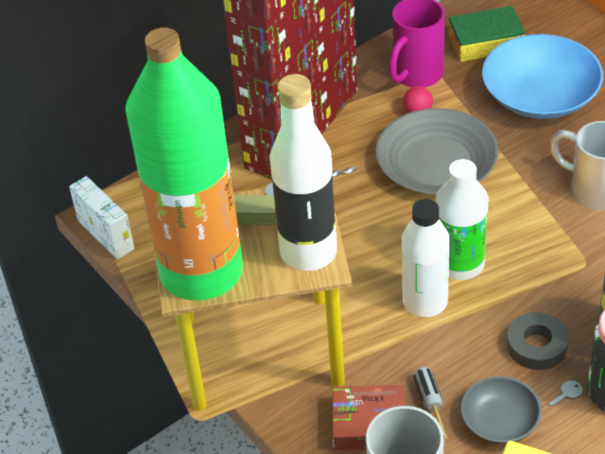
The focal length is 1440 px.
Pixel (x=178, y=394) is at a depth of 8.8 ft.
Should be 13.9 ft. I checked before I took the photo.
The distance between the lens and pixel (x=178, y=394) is 13.9 ft.
